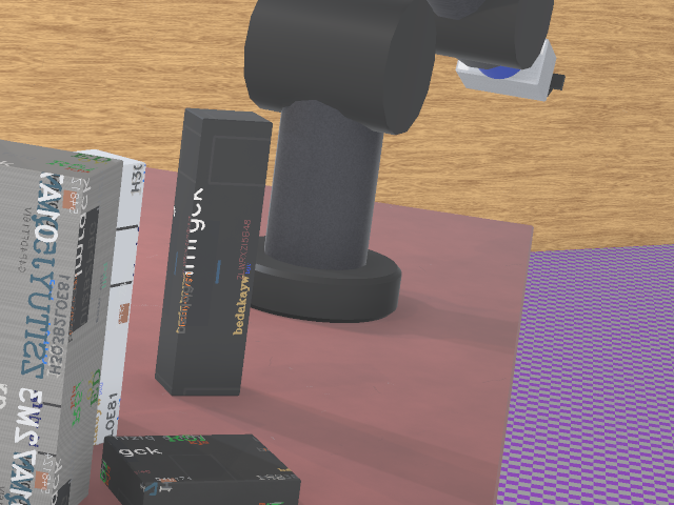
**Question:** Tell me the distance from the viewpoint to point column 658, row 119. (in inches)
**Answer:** 204

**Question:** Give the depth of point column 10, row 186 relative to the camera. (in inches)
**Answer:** 39.3

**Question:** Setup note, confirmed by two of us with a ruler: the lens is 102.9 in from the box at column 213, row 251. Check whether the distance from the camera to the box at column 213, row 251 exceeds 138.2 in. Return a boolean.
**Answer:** false

